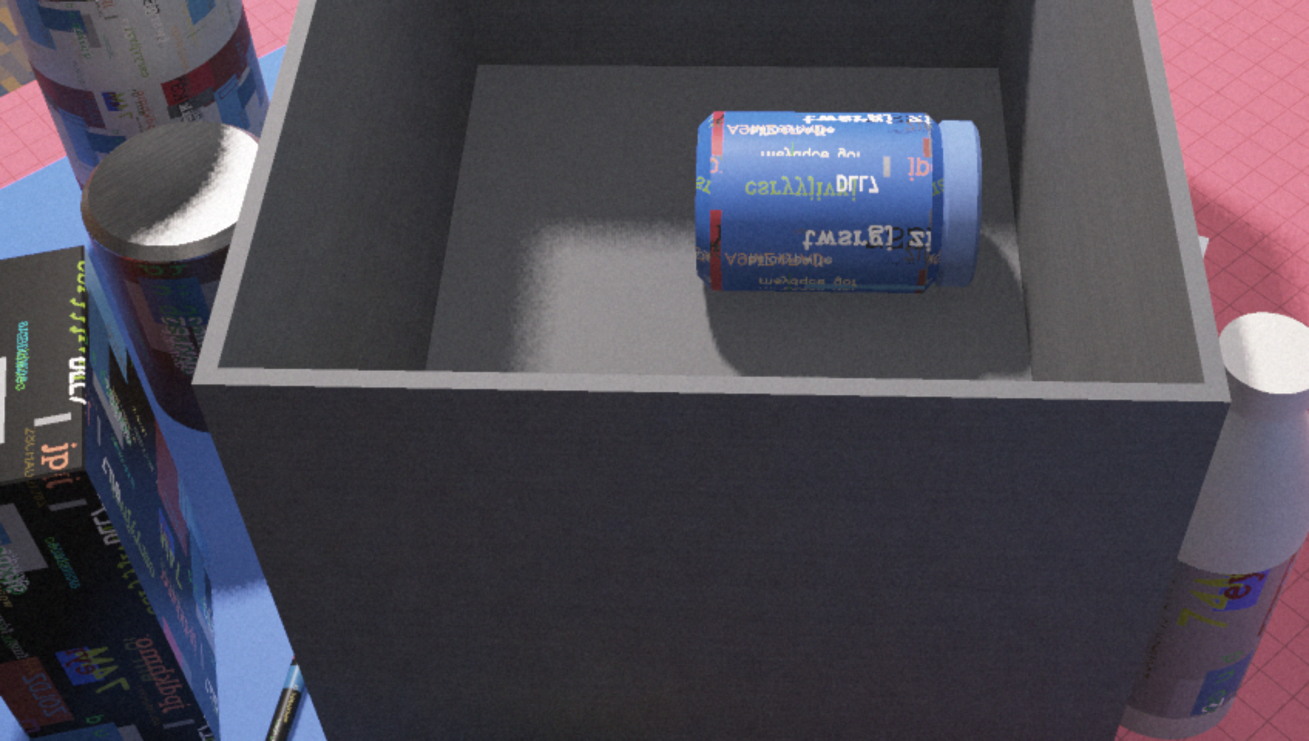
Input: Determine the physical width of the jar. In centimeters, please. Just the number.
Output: 7.2
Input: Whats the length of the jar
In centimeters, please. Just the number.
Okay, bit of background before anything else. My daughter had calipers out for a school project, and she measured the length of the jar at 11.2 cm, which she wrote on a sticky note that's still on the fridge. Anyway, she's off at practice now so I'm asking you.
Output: 11.2
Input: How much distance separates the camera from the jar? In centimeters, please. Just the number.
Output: 69.7
